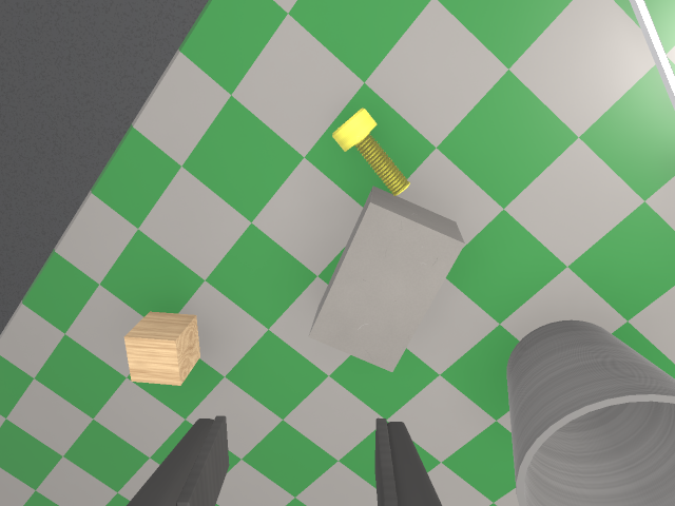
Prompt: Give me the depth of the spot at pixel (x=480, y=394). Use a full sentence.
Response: The spot at pixel (x=480, y=394) is at a depth of 26.6 cm.

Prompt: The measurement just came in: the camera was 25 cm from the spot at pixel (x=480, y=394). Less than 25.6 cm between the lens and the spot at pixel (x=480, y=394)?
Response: yes

